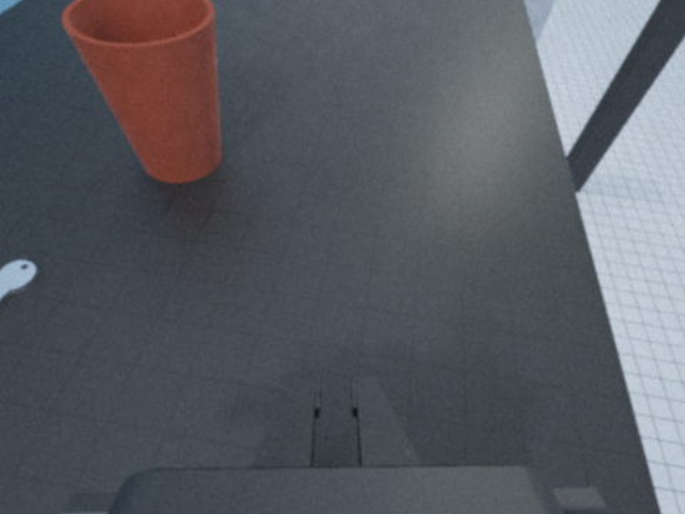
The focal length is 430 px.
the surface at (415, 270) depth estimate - 24.4cm
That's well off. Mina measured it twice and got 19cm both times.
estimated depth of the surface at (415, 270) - 19cm
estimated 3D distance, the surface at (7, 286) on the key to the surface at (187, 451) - 10.1cm
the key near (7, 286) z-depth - 16.9cm
